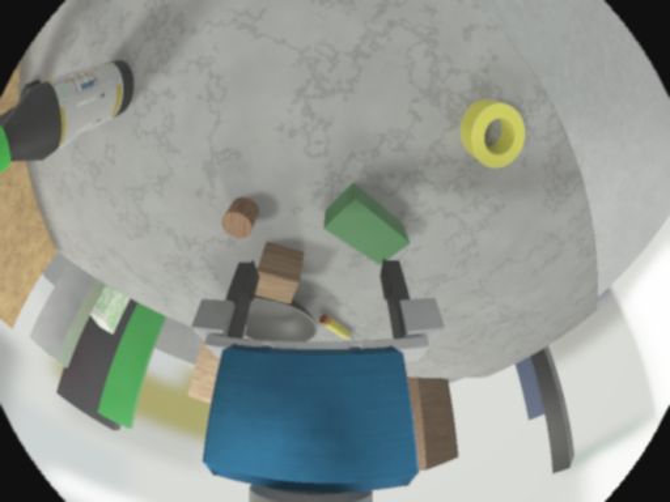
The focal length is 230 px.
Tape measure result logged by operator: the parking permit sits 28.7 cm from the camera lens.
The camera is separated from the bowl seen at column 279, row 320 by 35 cm.
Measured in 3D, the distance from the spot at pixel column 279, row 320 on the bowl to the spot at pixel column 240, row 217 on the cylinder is 21.8 cm.
